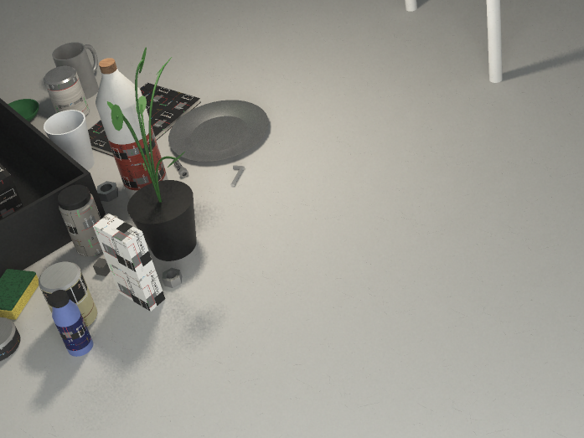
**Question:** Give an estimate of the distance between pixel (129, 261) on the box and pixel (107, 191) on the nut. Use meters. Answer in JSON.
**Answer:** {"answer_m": 0.4}

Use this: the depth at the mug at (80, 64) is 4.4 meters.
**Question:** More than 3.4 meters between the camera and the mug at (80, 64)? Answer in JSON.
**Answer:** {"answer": true}

